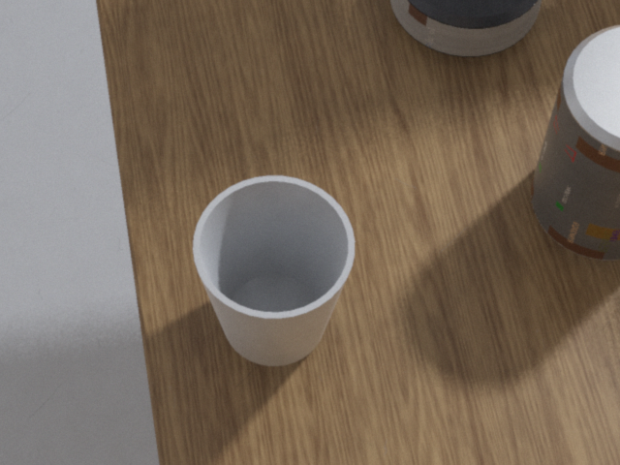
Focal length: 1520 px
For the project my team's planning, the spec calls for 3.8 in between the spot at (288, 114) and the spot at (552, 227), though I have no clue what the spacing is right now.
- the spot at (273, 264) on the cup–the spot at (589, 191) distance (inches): 6.3
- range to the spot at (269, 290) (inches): 30.1
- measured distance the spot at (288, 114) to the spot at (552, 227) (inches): 6.1
